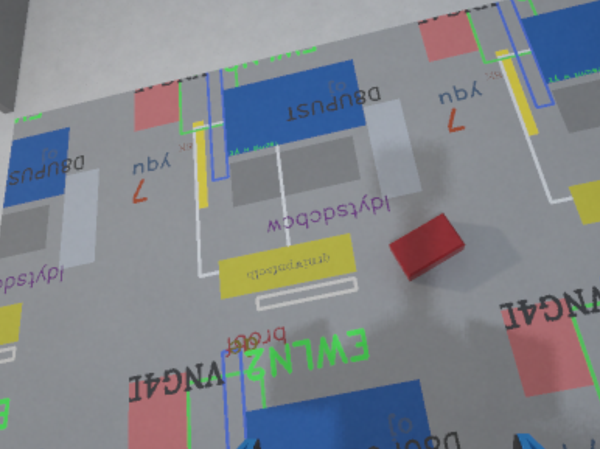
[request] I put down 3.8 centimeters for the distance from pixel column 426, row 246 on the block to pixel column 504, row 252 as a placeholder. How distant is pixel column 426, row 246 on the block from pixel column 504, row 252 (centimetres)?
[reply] 4.2 centimeters.
